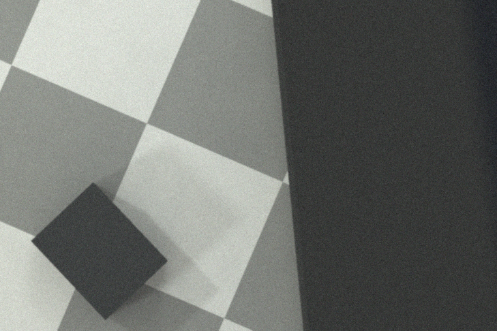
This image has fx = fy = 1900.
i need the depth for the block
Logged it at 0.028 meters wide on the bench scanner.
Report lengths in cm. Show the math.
Real span = 2.8 cm (your figure)
Edge pixels: (62, 211), (136, 290)
Span in the image = √((136 - 62)² + (290 - 211)²) = 108 px
Distance = focal length · real span / span in the image = 1900 · 2.8 / 108 = 49.3 cm
